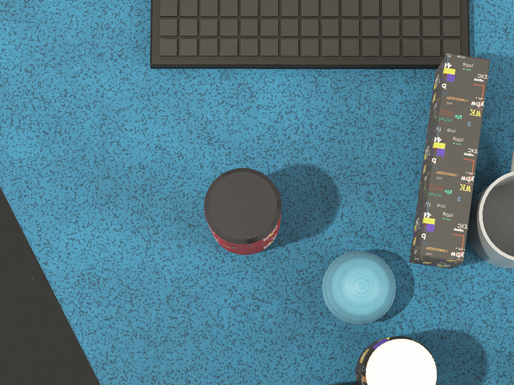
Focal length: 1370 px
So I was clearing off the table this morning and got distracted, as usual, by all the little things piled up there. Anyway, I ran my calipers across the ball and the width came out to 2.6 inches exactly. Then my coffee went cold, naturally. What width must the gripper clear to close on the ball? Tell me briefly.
The span of the ball from edge to edge is 2.6 inches.
